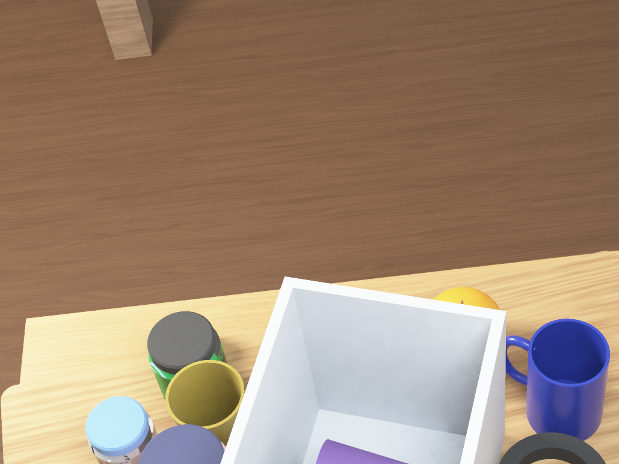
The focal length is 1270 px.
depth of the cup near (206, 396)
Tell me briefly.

About 1.259 meters from the camera.

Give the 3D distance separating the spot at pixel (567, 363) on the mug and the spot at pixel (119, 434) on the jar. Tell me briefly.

It comes to 0.446 meters.

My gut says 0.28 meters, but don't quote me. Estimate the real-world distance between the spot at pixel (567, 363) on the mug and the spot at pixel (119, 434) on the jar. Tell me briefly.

Roughly 0.446 meters.

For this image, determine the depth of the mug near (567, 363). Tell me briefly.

1.262 meters, roughly.

